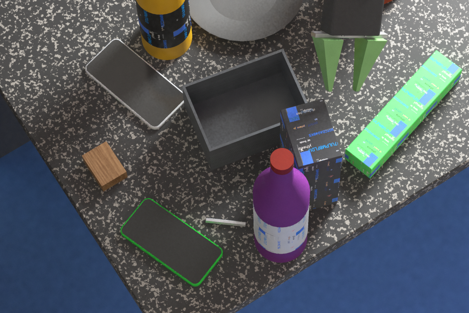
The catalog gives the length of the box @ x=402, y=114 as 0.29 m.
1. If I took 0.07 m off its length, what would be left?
That comes to 0.22 m.
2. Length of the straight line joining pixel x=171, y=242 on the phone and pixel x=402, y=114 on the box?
Straight line: 0.52 m.
